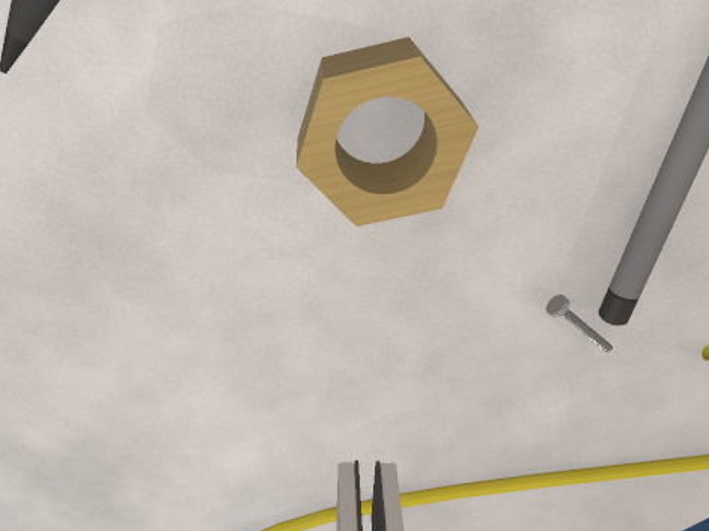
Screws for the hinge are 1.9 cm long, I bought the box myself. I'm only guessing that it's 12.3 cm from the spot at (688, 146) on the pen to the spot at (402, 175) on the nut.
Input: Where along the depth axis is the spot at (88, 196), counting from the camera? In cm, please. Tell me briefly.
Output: 18.4 cm, roughly.
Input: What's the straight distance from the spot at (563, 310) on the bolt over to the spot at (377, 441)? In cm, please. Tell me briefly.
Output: About 8.2 cm.
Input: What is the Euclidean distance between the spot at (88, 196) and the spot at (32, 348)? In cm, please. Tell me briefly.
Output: Somewhere around 6 cm.
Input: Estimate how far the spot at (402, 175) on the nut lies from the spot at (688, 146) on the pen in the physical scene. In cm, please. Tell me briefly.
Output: Estimated: 7.5 cm.
